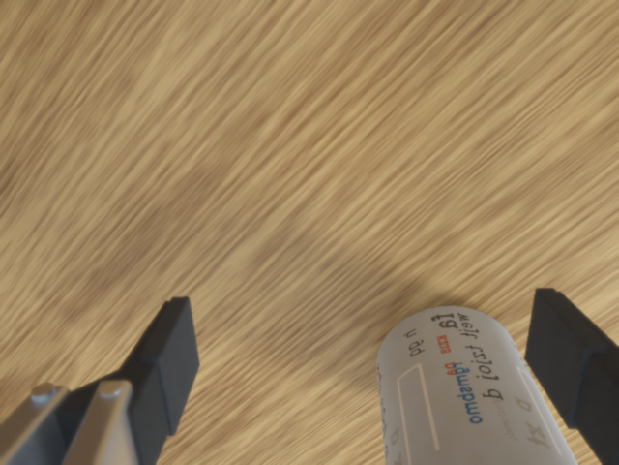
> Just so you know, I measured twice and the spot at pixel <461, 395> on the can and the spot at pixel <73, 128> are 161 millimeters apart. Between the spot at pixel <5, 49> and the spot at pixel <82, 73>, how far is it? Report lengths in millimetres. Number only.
27
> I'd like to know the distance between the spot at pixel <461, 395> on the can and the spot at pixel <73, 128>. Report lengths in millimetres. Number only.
161
